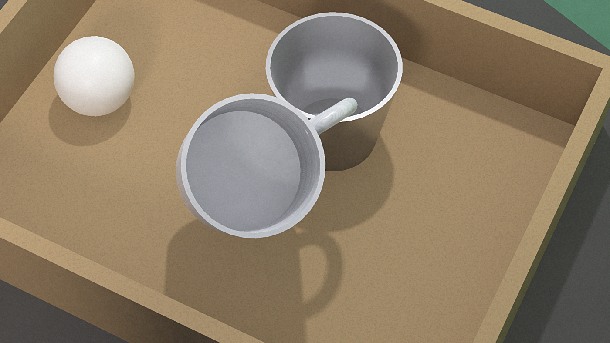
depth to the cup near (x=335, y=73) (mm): 854
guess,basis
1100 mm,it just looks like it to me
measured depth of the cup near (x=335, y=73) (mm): 854
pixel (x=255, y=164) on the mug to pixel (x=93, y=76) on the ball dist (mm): 138
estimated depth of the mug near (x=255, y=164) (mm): 776
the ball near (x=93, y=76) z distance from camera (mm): 827
